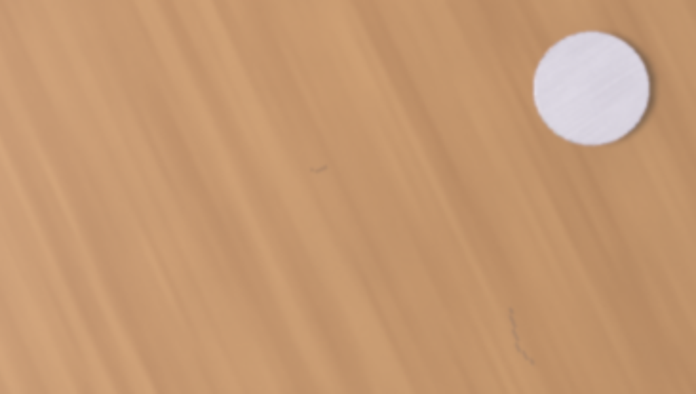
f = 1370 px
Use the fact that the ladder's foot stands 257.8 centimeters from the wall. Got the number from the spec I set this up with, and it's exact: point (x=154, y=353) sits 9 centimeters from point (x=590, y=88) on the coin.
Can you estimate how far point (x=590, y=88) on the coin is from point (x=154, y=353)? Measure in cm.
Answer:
9 cm
